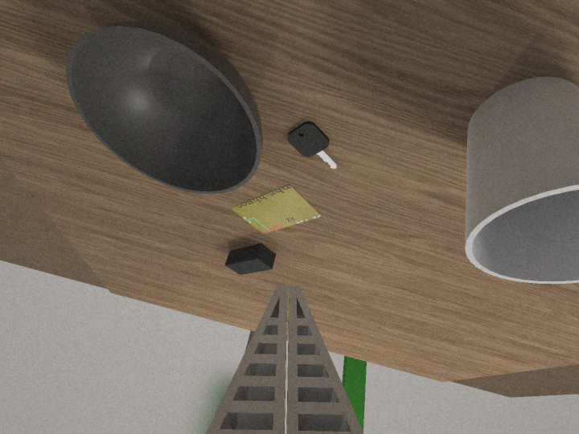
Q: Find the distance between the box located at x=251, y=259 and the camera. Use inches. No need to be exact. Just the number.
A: 15
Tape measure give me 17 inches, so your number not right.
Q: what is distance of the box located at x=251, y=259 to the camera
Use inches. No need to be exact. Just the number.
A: 17
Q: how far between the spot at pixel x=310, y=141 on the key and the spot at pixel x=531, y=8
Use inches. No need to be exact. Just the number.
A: 6
